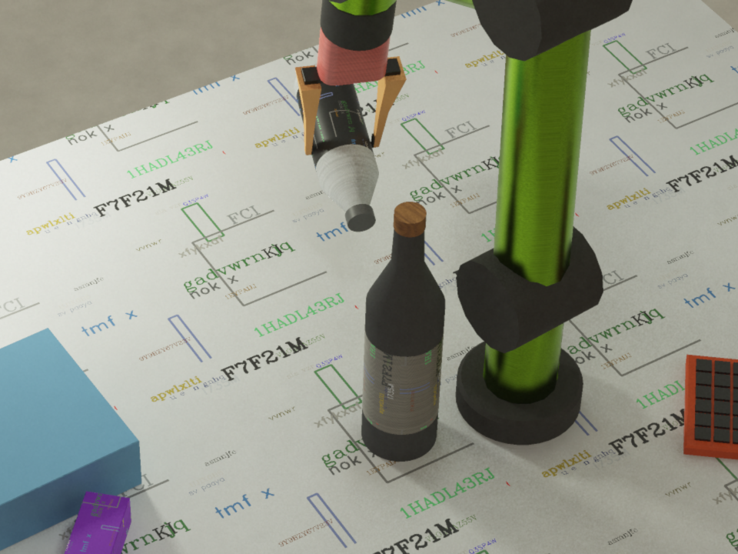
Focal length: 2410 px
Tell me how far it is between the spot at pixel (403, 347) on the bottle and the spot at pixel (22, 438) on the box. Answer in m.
The 3D distance between the spot at pixel (403, 347) on the bottle and the spot at pixel (22, 438) on the box comes to 0.38 meters.

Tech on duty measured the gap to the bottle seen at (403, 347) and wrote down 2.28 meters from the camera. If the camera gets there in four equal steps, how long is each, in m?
Going by the figure you gave, it's 0.57 meters.

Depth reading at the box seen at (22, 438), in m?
The box seen at (22, 438) has a depth from the camera of 2.32 meters.

